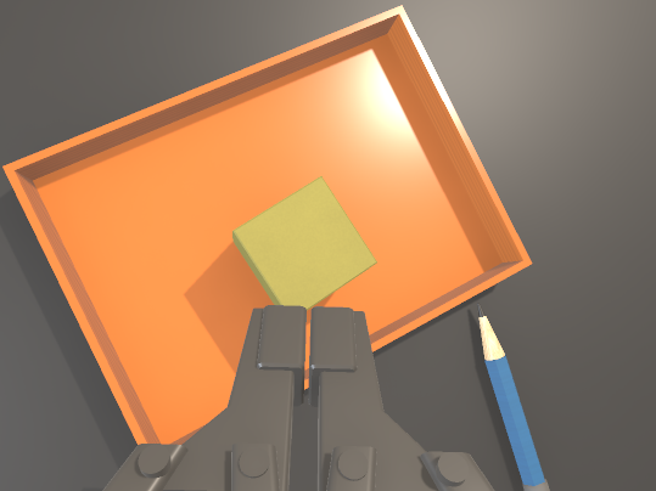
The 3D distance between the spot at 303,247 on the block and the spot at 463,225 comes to 8.6 centimeters.
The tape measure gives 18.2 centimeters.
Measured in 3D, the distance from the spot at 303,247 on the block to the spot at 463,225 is 18.2 centimeters.
